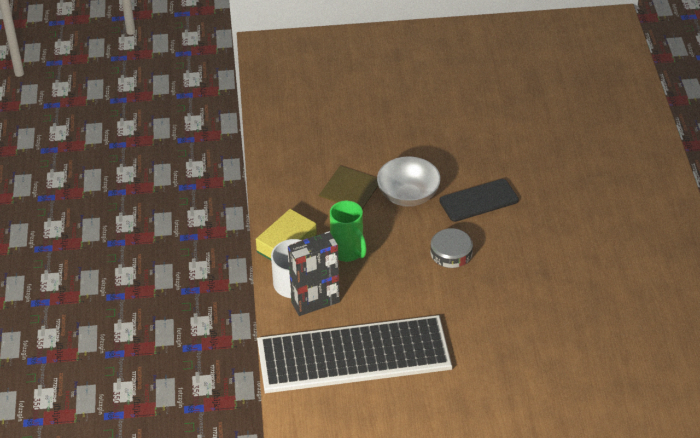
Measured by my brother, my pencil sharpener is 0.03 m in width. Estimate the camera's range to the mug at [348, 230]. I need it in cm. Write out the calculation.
Actual span ≈ 6.7 cm
Endpoints: (330, 232), (362, 229)
Span in the image = √((362 − 330)² + (232 − 229)²) = 32 px
Focal length ≈ 1600 px
Distance from the camera = focal length × actual span / span in the image = 1600 × 6.7 / 32 = 335.0 cm
